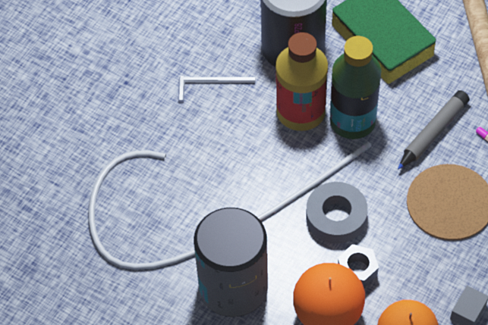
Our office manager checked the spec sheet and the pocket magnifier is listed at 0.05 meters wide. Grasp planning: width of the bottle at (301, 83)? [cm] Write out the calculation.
Distance ≈ 155.1 cm
Edge pixels: (276, 81), (326, 81)
Size in pixels = 326 - 276 = 50 px
Focal length ≈ 1430 px
True size = distance · size in pixels / focal length = 155.1 · 50 / 1430 = 5.4 cm
